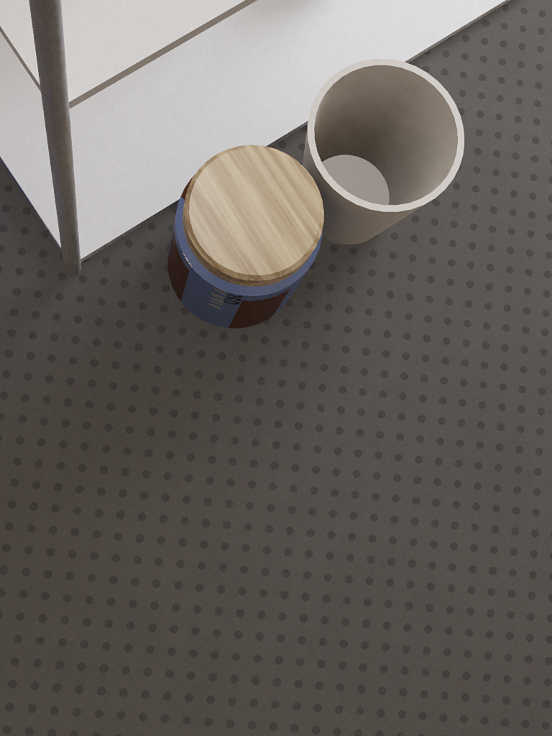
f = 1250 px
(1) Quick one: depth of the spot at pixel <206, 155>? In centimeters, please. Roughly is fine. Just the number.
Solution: 64
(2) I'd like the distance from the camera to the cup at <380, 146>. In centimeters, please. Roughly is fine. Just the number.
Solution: 63
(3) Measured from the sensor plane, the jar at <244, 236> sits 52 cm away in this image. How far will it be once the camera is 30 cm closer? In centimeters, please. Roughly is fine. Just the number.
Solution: 22
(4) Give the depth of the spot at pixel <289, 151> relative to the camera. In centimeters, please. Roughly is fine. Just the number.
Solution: 63
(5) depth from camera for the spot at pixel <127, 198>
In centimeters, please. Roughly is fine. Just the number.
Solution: 61
